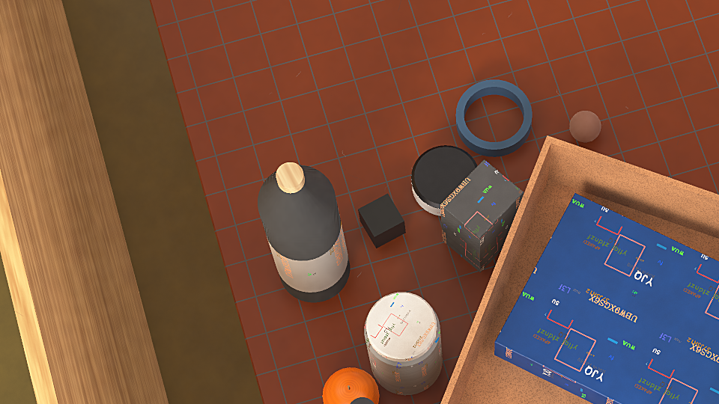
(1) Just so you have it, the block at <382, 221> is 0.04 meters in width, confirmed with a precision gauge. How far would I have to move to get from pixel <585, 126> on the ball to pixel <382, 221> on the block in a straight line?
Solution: Pixel <585, 126> on the ball and pixel <382, 221> on the block are 0.24 meters apart.
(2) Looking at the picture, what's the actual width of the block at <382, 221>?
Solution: For the block at <382, 221>, the width is 0.04 meters.
